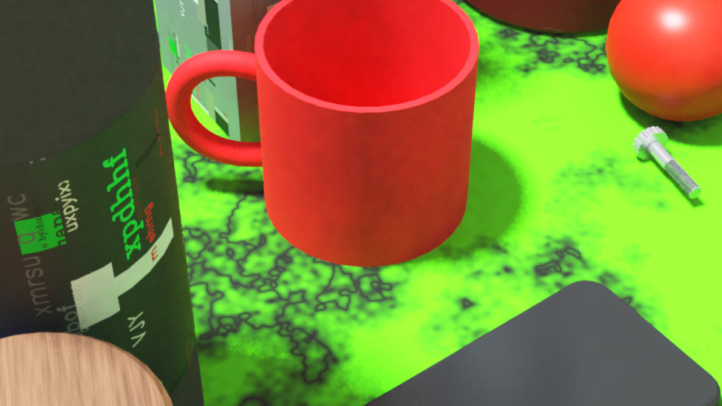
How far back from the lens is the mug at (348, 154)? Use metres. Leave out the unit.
0.477
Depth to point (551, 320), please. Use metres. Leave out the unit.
0.486
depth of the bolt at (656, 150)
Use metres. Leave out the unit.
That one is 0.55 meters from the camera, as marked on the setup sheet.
0.55
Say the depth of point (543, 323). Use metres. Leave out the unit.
0.484
